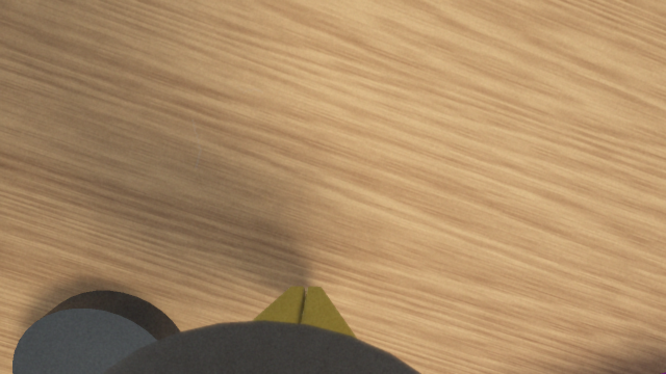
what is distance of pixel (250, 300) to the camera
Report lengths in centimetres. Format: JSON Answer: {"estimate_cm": 13.8}
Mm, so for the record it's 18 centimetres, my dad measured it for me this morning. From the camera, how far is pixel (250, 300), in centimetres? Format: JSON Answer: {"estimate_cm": 18}
